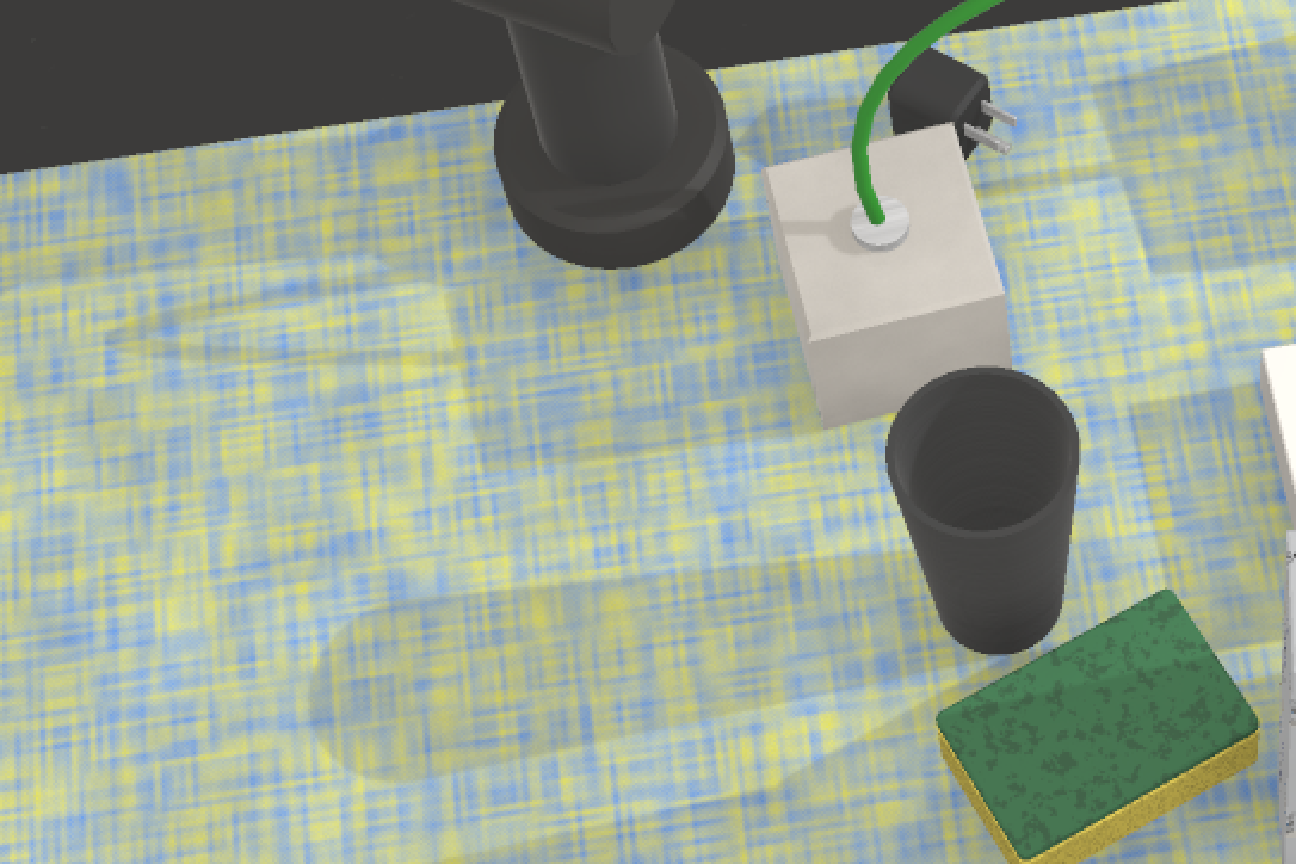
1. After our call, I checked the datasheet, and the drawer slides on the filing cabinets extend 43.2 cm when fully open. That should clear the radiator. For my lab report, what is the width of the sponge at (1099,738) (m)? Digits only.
0.07
